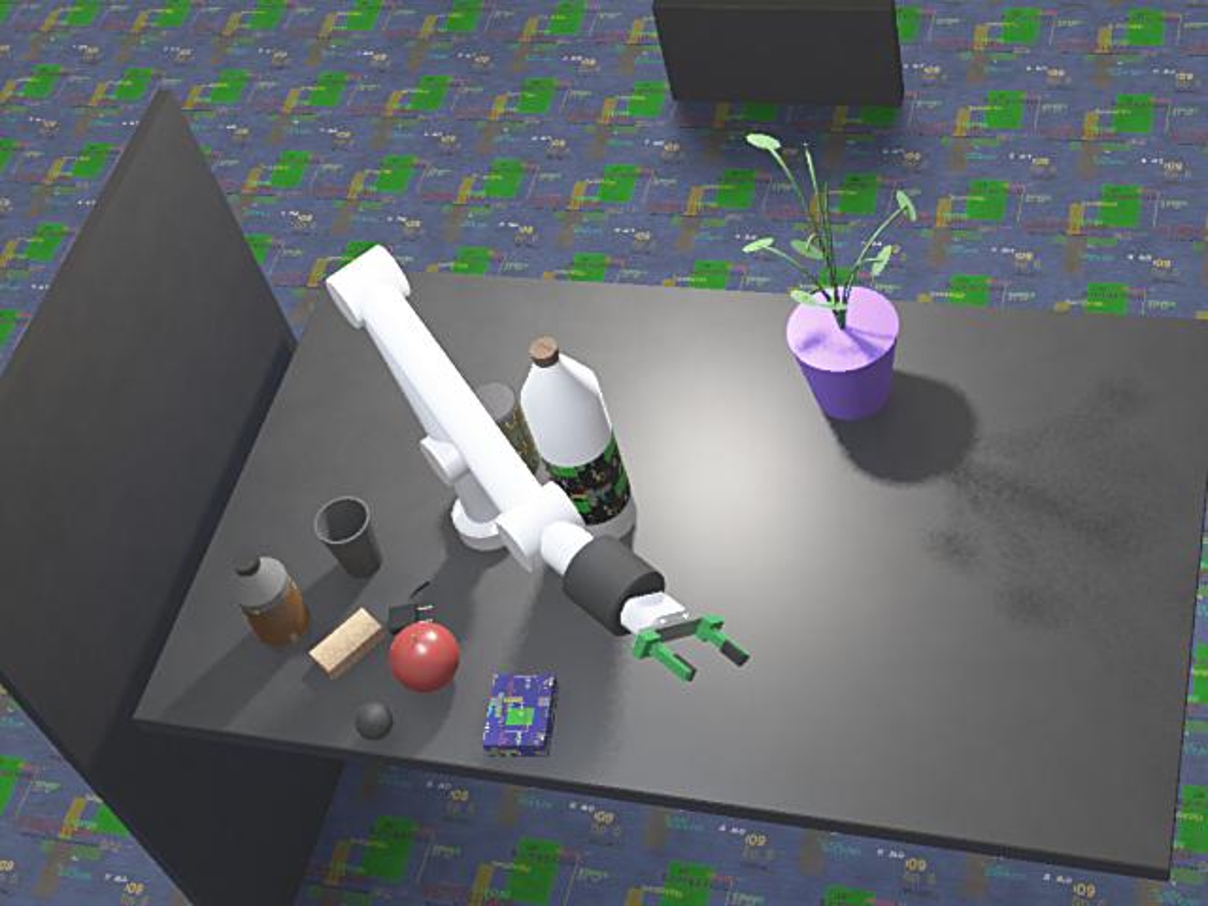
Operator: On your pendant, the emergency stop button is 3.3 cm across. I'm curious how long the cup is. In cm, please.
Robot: About 10 cm
